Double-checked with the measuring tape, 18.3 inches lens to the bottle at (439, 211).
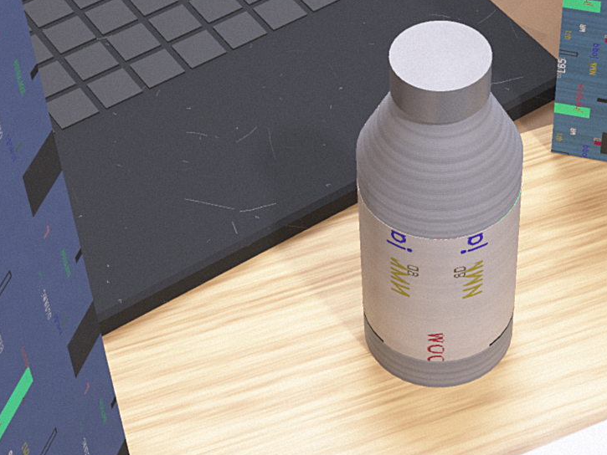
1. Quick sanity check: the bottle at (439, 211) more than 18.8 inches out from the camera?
nope
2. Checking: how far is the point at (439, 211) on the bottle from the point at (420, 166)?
Straight line: 0.6 inches.
